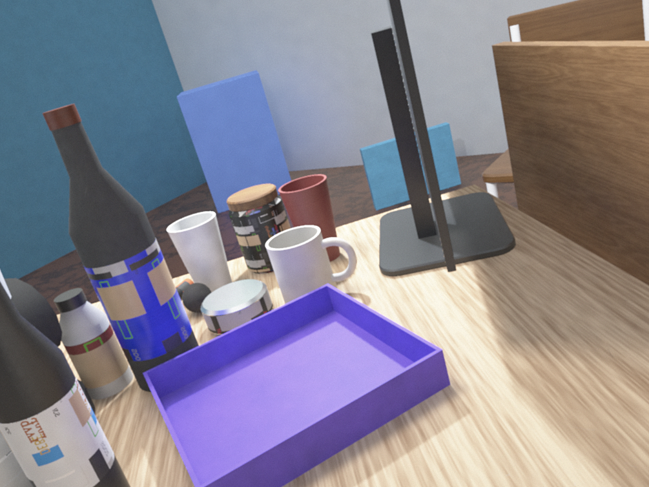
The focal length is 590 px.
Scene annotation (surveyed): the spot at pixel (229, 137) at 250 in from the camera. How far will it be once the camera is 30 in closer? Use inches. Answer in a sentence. Going by the figure you gave, it's 220 in.
